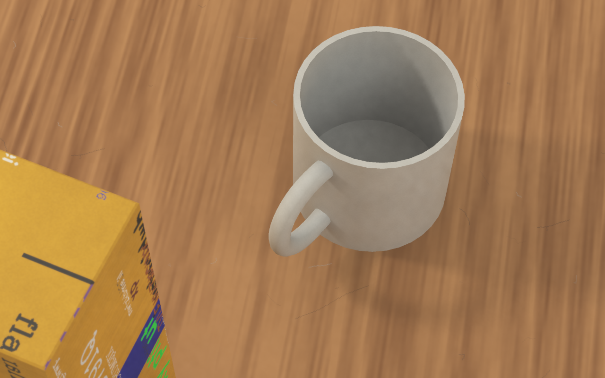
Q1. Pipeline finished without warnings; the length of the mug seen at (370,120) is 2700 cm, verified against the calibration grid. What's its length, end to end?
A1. About 11 cm, going by the photo. Is 2700 cm a typo?

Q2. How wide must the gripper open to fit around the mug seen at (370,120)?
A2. 7.5 cm

